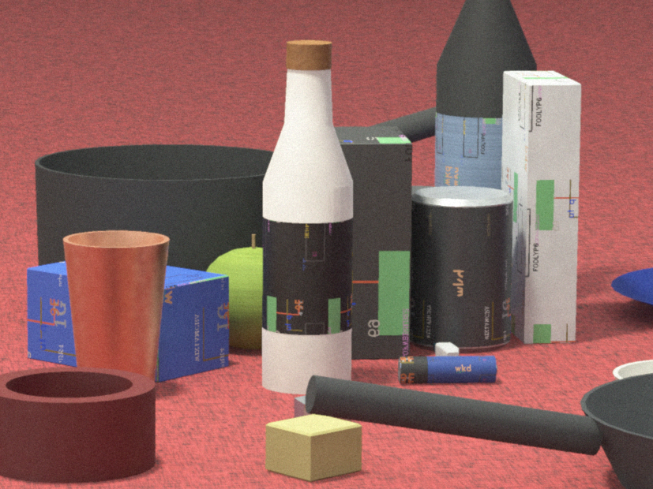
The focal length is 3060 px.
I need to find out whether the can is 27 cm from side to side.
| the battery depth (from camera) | 206 cm. |
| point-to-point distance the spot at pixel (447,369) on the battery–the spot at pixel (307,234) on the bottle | 14 cm. |
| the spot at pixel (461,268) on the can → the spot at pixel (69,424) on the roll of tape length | 46 cm. |
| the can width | 7 cm. |
